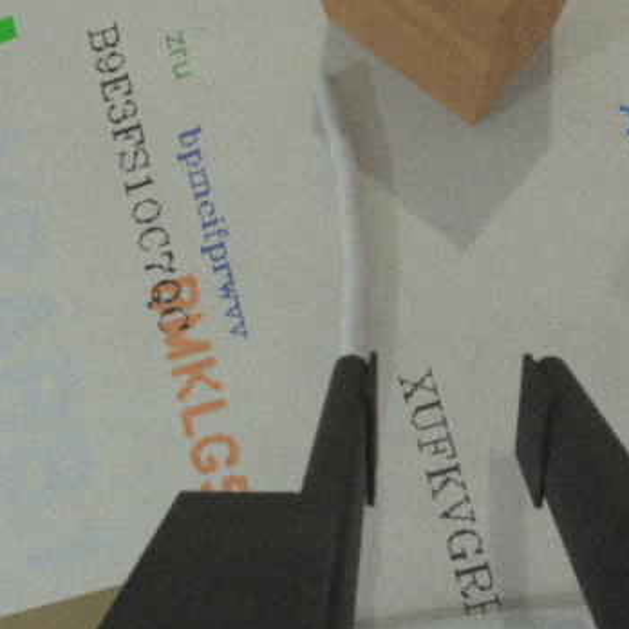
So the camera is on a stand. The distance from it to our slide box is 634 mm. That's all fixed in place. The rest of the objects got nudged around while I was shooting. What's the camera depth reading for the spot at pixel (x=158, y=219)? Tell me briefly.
The spot at pixel (x=158, y=219) sits about 142 mm away.
